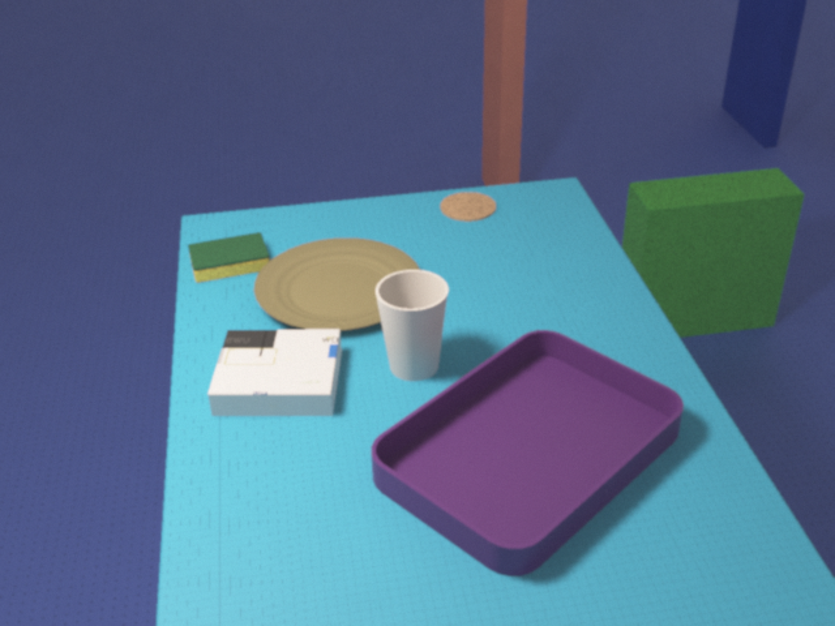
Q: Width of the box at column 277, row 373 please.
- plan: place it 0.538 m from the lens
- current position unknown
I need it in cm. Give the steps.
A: Depth ≈ 114.7 cm
Edges: (214, 372), (337, 372)
Size in pixels = 337 − 214 = 123 px
Focal length ≈ 980 px
Physical size = depth × size in pixels ÷ focal length = 114.7 × 123 ÷ 980 = 14.4 cm
